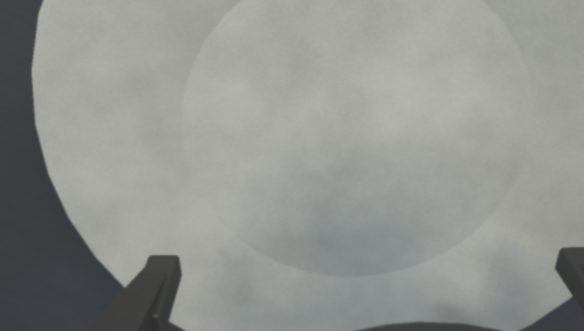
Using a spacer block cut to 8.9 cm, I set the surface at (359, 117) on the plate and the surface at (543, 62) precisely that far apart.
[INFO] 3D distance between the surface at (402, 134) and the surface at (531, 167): 7 cm.
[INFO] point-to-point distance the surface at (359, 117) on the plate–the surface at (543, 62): 8.9 cm.
